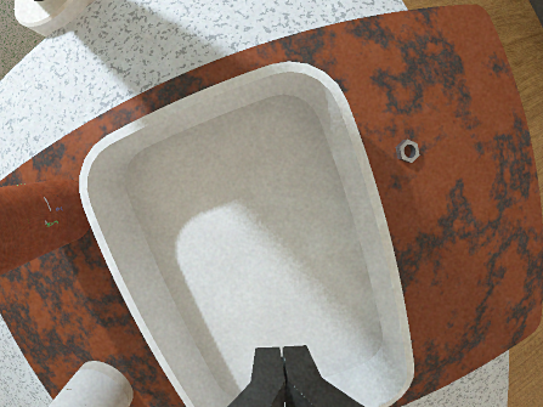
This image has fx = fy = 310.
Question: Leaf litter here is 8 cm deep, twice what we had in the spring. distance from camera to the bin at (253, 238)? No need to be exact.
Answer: 23 cm

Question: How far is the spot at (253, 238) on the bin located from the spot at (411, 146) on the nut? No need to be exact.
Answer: 14 cm

